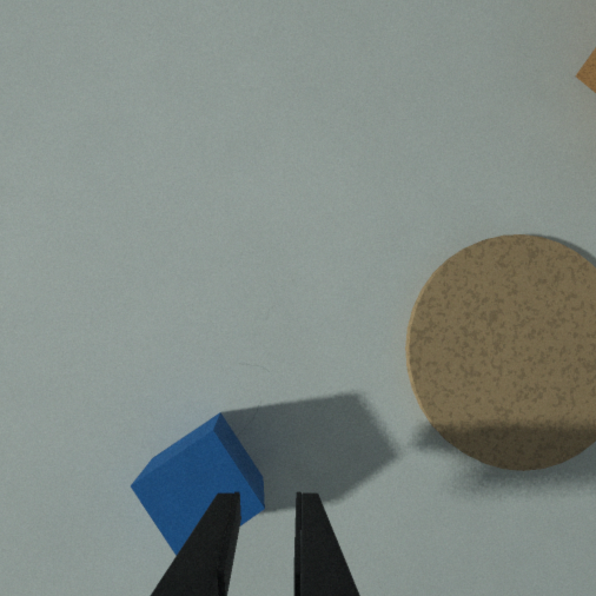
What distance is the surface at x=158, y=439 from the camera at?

About 153 millimetres

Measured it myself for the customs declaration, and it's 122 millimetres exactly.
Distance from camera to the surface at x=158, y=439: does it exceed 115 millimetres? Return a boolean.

True

